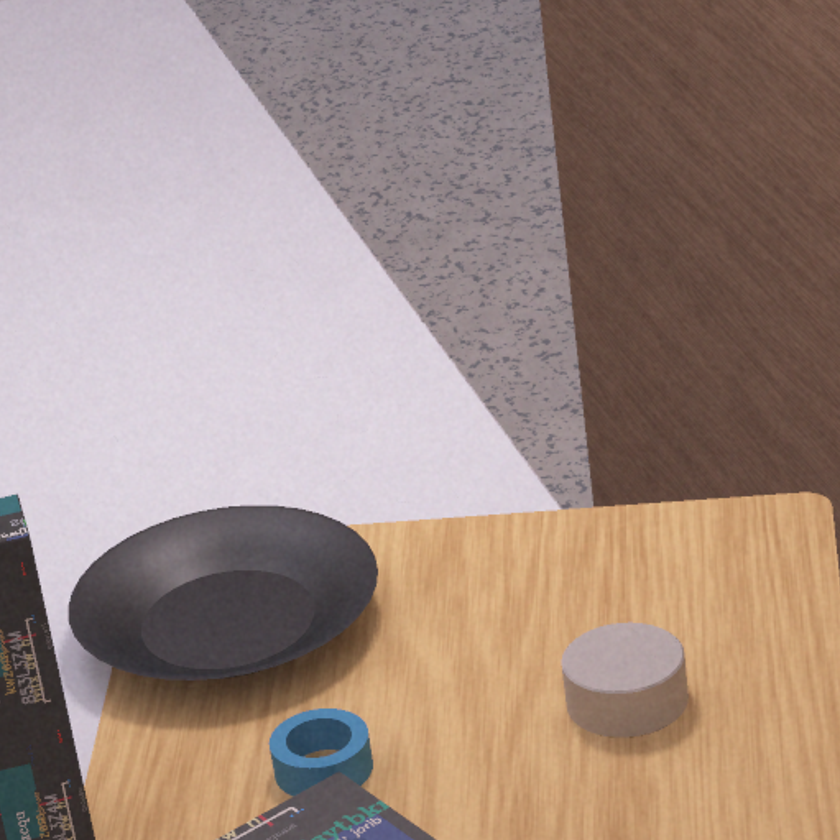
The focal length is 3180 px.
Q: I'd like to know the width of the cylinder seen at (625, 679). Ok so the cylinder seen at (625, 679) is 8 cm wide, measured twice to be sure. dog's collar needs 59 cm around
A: 8 cm
